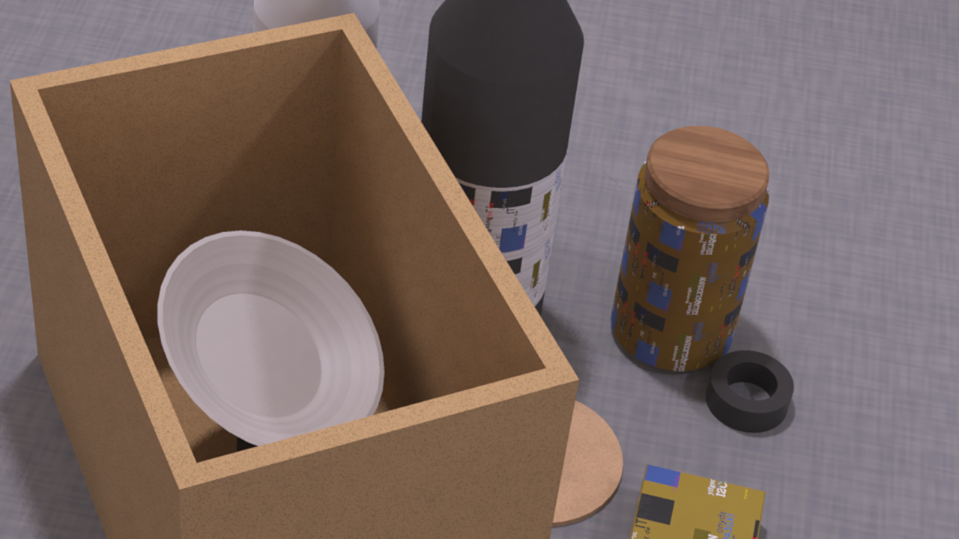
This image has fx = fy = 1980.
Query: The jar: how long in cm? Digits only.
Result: 15.9
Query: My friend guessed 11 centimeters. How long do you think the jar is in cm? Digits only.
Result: 15.9
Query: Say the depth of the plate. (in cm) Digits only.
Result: 112.3
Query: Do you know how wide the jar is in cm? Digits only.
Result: 7.8
